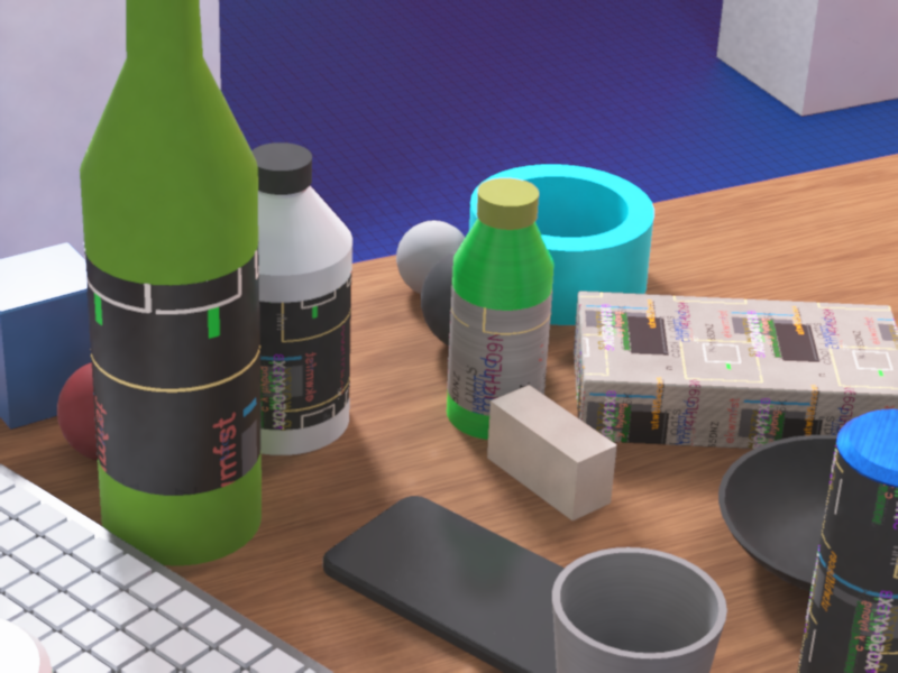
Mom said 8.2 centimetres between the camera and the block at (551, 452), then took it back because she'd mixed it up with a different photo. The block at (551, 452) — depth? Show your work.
True size ~ 4.2 cm
Edges: (526, 486), (574, 417)
Size in pixels = sqrt((574 - 526)**2 + (486 - 417)**2) = 84 px
Focal length ~ 1990 px
Depth = focal length * true size / size in pixels = 1990 * 4.2 / 84 = 99.5 cm
